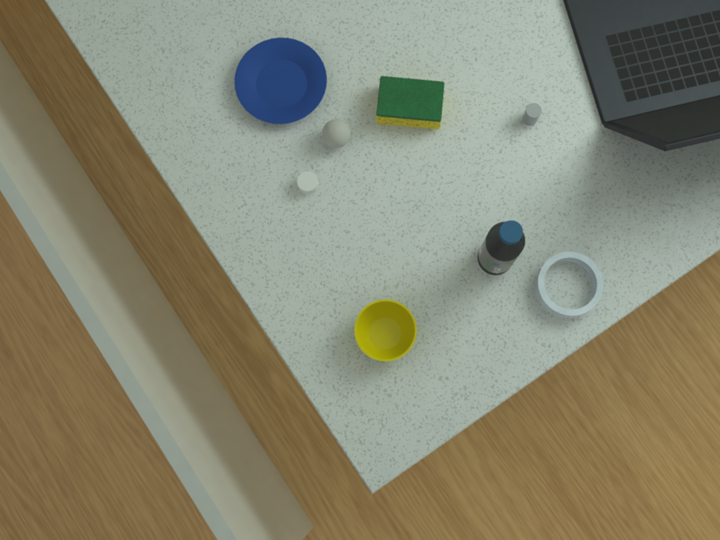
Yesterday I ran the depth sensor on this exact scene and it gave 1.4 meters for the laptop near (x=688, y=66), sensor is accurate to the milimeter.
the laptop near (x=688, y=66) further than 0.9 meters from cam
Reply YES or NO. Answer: YES
